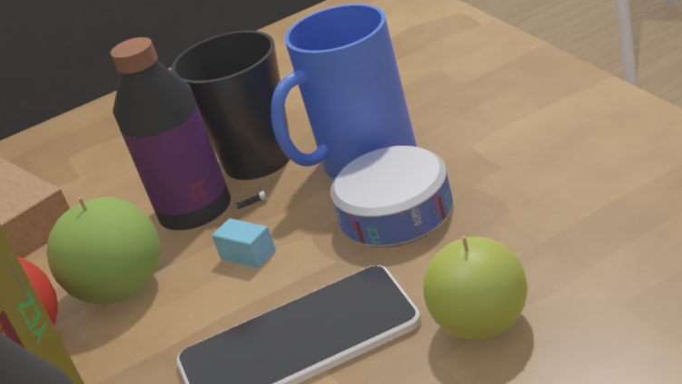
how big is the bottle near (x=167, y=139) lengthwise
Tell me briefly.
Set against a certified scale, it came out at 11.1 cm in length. 11.1 cm end to end.
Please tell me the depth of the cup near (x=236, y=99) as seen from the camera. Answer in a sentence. The depth is 61.3 cm.
